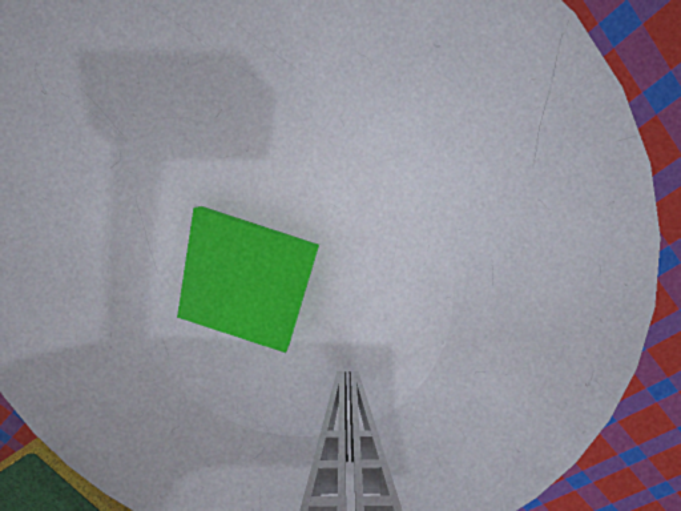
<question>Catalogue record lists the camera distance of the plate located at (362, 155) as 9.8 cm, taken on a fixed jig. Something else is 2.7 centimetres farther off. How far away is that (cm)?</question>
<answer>12.5 centimetres.</answer>
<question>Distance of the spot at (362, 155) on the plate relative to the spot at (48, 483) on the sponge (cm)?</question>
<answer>About 18.7 centimetres.</answer>
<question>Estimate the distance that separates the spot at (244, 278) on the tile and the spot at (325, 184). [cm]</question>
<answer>About 4.8 centimetres.</answer>
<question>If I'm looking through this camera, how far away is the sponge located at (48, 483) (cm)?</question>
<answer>About 12 centimetres.</answer>
